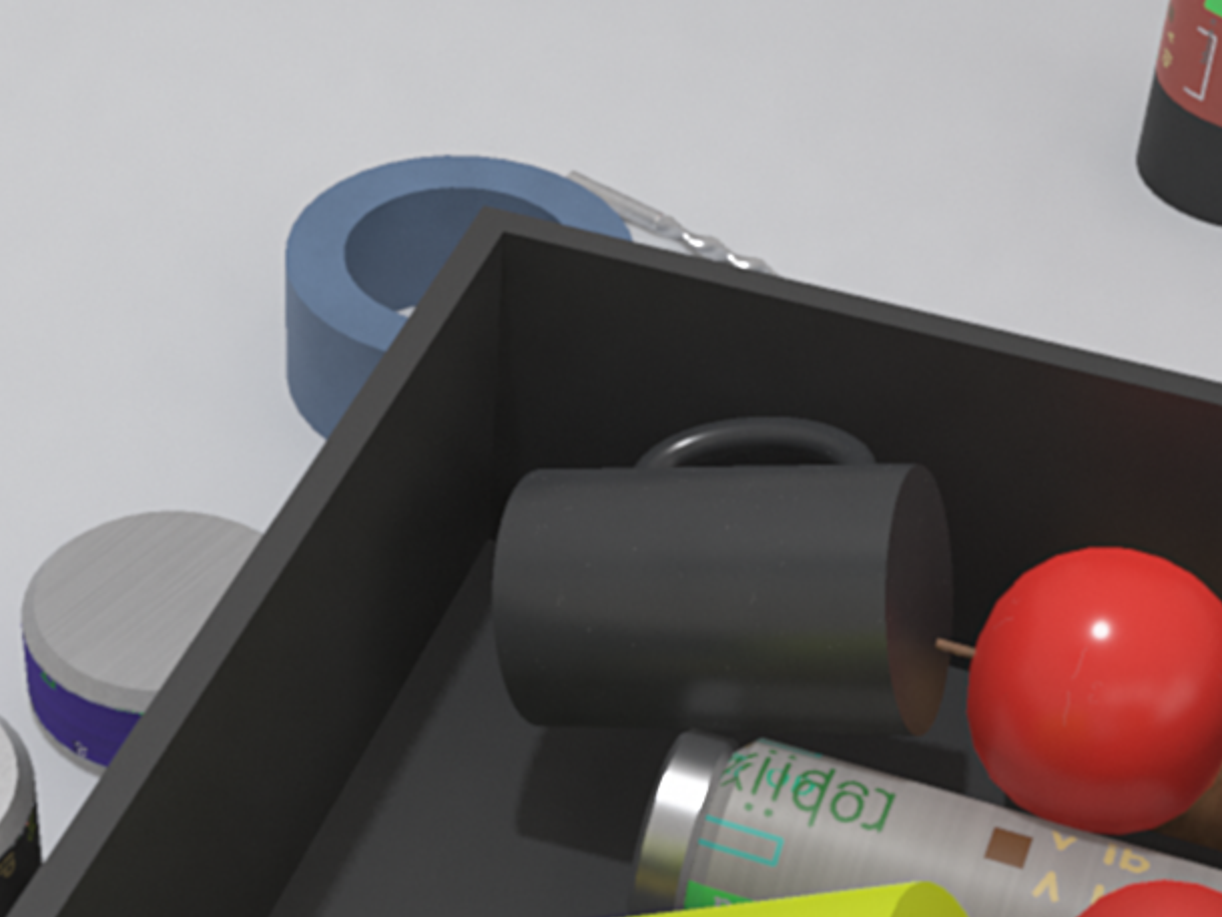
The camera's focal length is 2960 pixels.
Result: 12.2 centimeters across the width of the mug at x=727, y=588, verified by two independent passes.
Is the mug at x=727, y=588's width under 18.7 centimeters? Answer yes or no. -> Yes
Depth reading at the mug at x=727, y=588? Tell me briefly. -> Depth: 75.8 centimeters.
